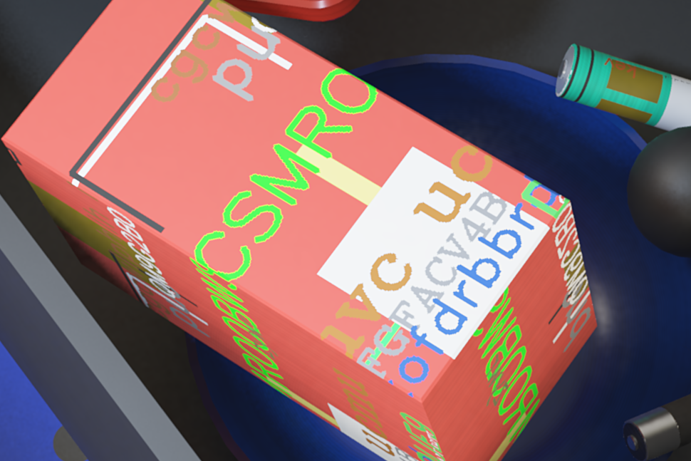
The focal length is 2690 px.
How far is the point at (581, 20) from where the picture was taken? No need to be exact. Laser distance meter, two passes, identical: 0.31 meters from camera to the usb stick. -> Around 0.96 meters.
